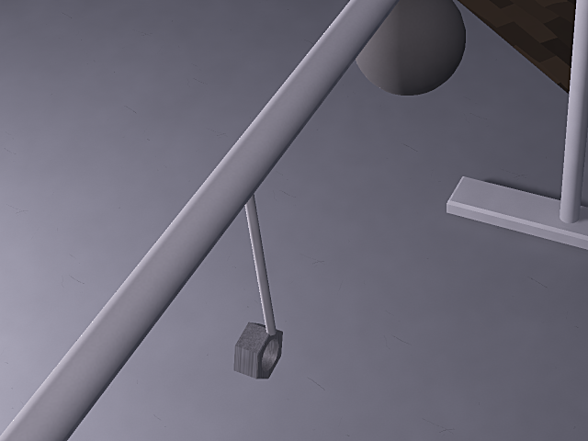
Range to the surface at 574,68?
~68.7 cm
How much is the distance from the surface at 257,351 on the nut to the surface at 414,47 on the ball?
~11.4 cm
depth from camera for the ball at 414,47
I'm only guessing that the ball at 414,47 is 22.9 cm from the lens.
~39.4 cm
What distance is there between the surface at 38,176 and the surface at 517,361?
~38.3 cm
